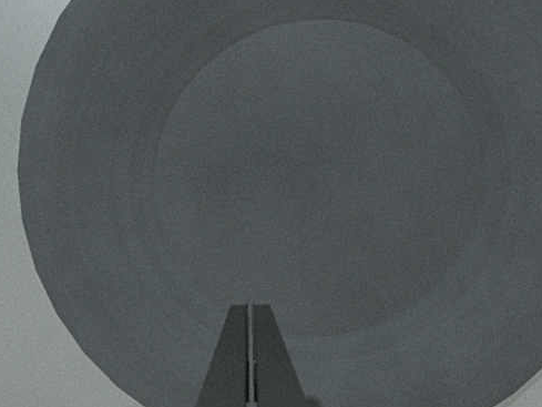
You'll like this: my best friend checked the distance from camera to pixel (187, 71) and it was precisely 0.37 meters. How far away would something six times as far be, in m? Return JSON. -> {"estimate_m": 2.22}
